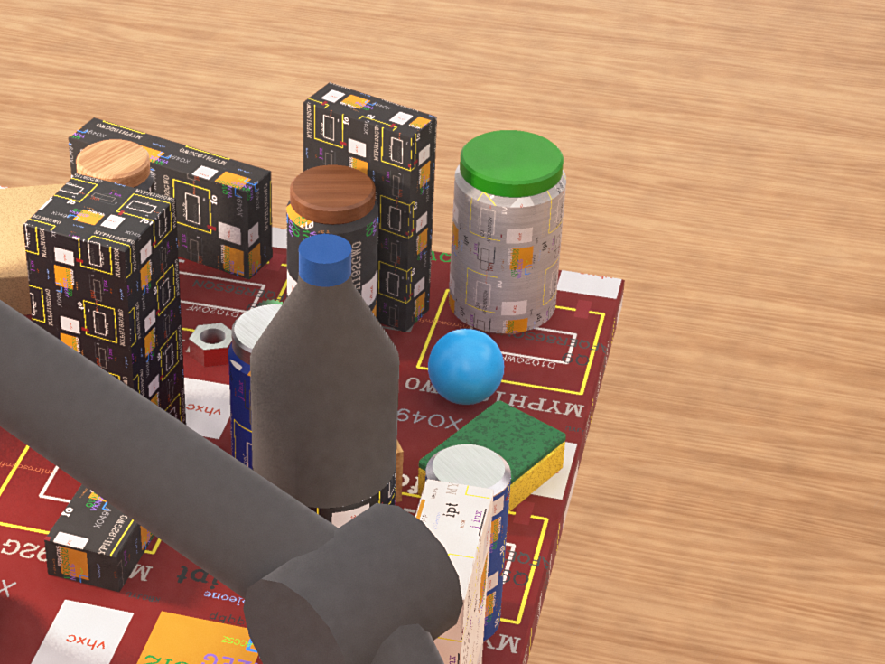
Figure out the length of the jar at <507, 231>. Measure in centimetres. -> 16
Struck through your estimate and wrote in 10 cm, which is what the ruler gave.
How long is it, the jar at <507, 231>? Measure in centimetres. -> 10
